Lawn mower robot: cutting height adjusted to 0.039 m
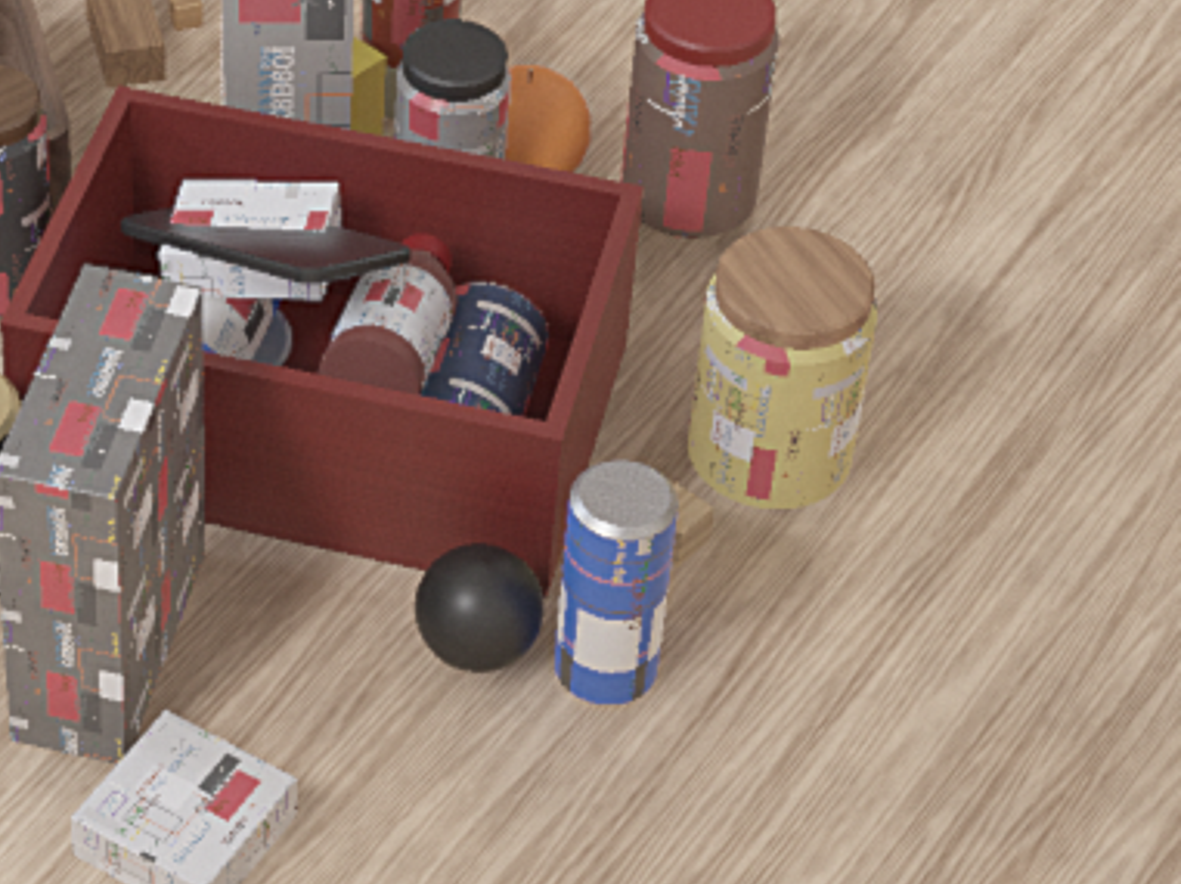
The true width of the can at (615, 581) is 0.05 m.
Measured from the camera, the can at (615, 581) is 1.73 m away.
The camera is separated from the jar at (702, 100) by 1.97 m.
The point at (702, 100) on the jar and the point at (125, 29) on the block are 0.38 m apart.
